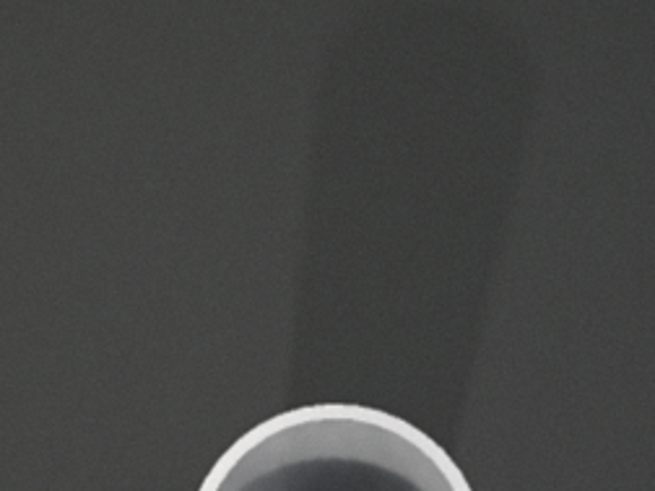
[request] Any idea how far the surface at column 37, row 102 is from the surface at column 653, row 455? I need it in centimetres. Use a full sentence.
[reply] As the crow flies, the surface at column 37, row 102 to the surface at column 653, row 455 is 25.3 cm.
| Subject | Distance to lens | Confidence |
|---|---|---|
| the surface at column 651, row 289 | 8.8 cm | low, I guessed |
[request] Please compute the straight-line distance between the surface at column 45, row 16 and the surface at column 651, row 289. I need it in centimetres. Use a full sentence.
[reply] Taking depth into account, the surface at column 45, row 16 and the surface at column 651, row 289 are 24.9 cm apart.
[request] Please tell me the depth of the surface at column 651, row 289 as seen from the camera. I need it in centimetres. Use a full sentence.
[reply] The camera is separated from the surface at column 651, row 289 by 32.5 cm.
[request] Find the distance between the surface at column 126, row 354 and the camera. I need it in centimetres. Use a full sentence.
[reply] In camera coordinates, the surface at column 126, row 354 has a depth of 32.2 cm.
